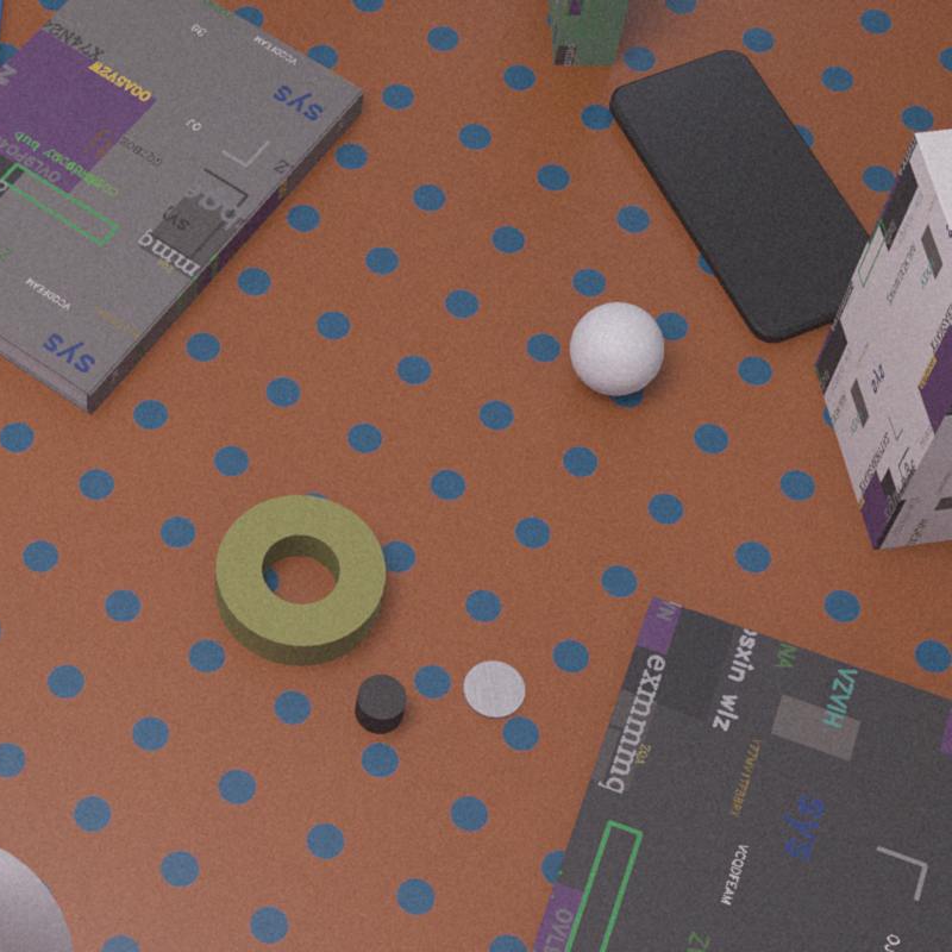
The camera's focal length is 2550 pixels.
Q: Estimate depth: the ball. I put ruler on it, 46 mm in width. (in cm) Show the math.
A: Actual size = 4.6 cm (as stated)
Edge pixels: (583, 381), (649, 316)
Size in pixels = sqrt((649 - 583)^2 + (381 - 316)^2) = 93 px
Depth = focal length * actual size / size in pixels = 2550 * 4.6 / 93 = 126.1 cm
